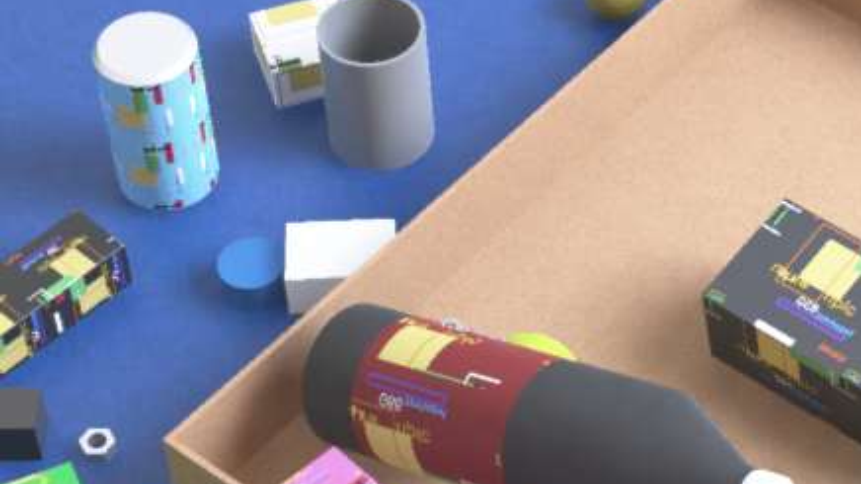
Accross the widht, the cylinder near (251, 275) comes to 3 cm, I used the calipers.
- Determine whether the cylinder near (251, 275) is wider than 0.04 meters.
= no
